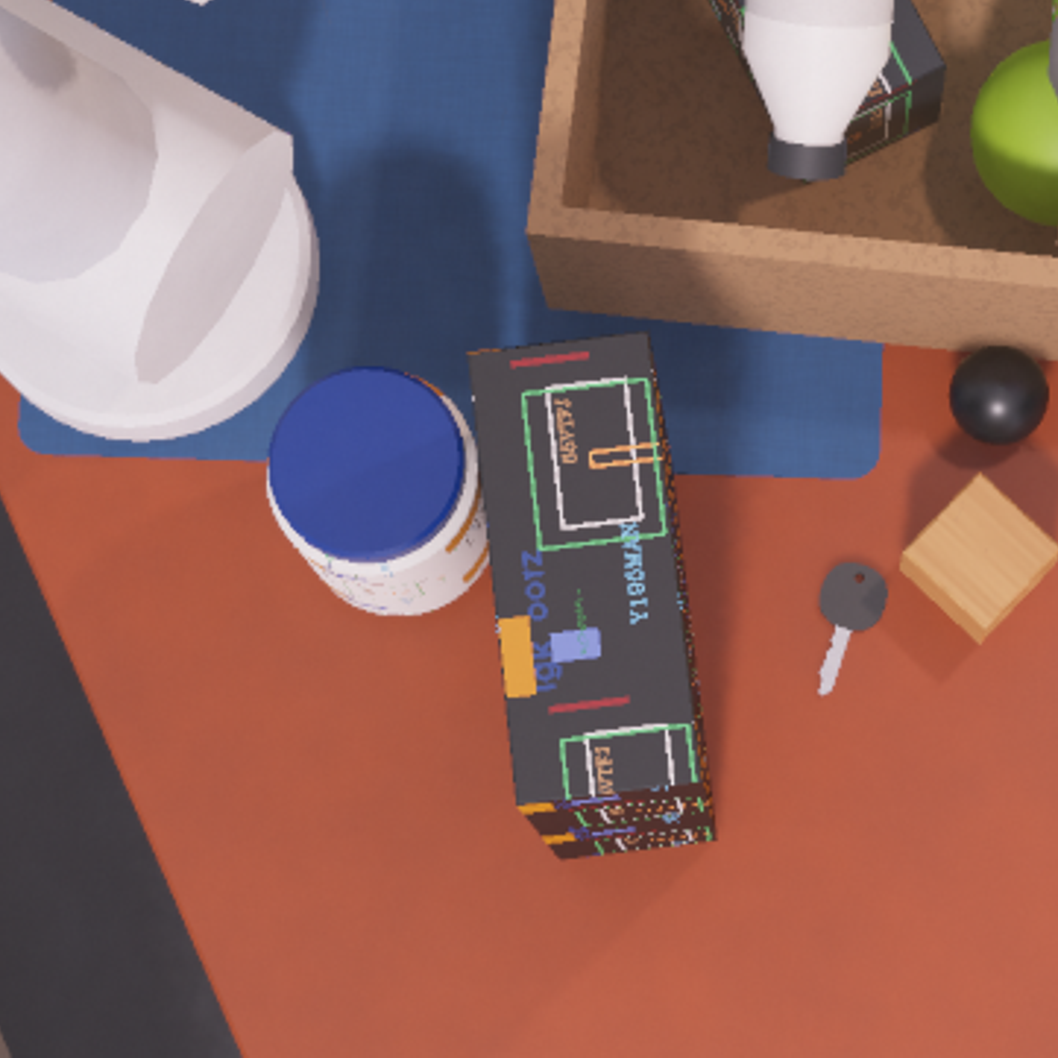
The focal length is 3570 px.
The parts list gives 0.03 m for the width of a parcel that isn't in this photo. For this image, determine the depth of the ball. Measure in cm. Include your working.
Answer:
Actual span ≈ 3.8 cm
Edges: (951, 395), (1047, 395)
Span in pixels = 1047 - 951 = 96 px
Distance from the camera = focal length × actual span / span in pixels = 3570 × 3.8 / 96 = 141.3 cm
